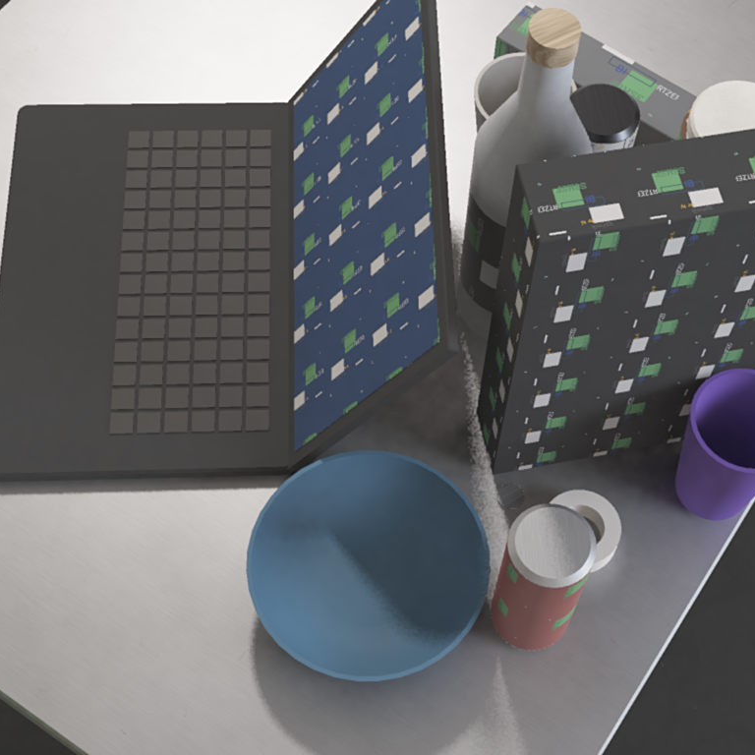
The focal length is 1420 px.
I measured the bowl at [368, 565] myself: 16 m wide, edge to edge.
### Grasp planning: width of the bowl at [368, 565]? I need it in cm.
Roughly 15.9 cm. The 16 m figure must have the wrong number or unit.

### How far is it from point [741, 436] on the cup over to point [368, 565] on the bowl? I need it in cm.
Around 27.4 cm.

